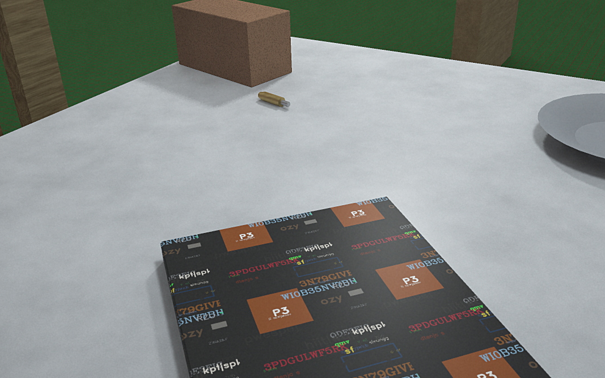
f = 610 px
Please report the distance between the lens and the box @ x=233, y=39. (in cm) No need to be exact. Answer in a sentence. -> It's roughly 70 centimeters from the lens.
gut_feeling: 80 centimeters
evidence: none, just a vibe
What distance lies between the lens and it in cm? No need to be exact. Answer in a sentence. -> Its depth is about 70 centimeters.
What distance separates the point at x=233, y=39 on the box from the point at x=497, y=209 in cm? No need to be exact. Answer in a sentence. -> They're about 38 centimeters apart.
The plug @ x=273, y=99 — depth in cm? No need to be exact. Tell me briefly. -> About 66 centimeters.
